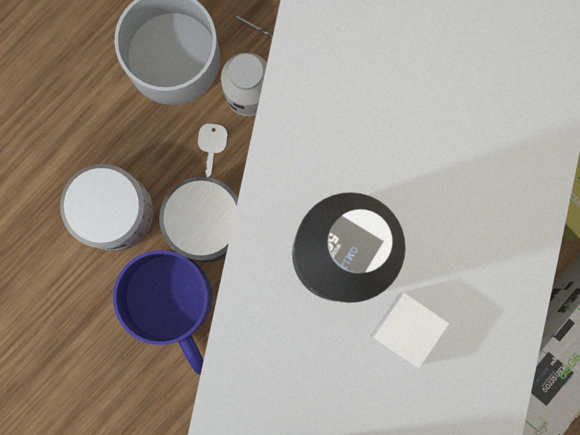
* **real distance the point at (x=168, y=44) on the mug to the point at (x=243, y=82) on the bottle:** 160 mm
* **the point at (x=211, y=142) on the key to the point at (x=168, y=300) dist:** 157 mm
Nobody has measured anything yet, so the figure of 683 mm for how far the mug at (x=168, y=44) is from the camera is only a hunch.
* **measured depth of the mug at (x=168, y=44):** 1373 mm
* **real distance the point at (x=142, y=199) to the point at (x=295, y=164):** 373 mm
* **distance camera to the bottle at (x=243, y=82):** 1241 mm
